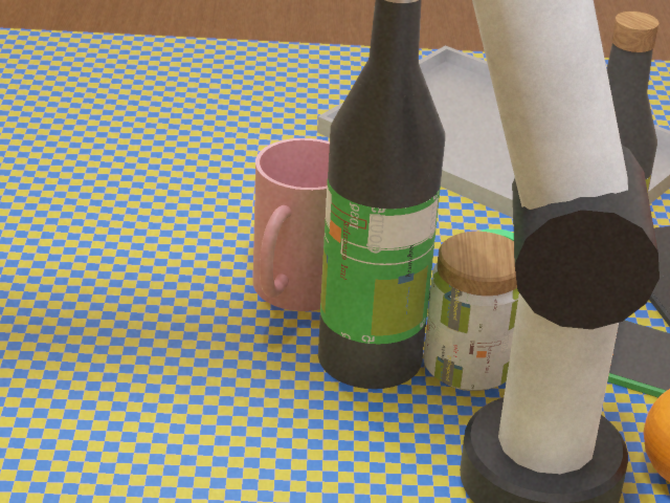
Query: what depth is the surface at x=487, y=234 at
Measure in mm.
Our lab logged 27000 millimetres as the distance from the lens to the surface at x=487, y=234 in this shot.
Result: About 1036 millimetres, going by the photo. Is 27000 millimetres a typo?
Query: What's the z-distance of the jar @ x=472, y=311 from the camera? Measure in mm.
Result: 1002 millimetres
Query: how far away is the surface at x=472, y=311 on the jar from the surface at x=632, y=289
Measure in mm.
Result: 188 millimetres
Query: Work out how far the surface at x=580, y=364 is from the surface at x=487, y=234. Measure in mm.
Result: 180 millimetres
